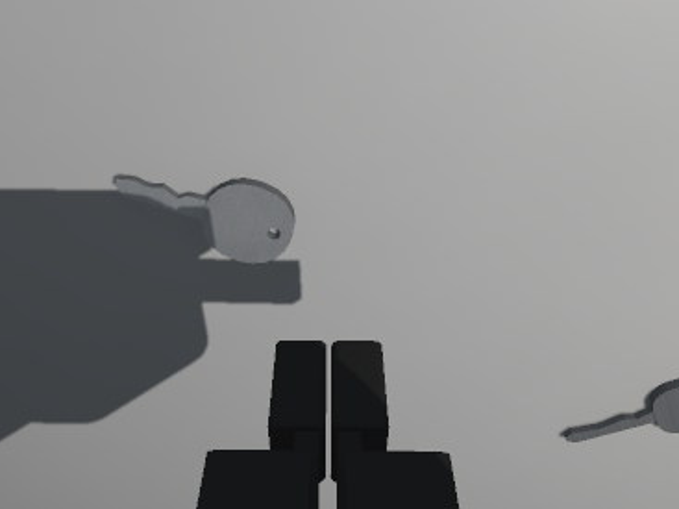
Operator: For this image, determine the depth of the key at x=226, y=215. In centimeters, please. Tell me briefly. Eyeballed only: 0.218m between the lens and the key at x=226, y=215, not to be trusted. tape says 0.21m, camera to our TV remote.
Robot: About 17.7 centimeters.
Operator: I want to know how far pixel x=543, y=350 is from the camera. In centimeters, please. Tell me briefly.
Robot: 20.9 centimeters, roughly.
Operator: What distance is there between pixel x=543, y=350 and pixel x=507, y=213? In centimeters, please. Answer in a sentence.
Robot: That's roughly 5.8 centimeters.
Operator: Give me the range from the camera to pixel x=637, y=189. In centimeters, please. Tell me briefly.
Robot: Depth: 17.3 centimeters.
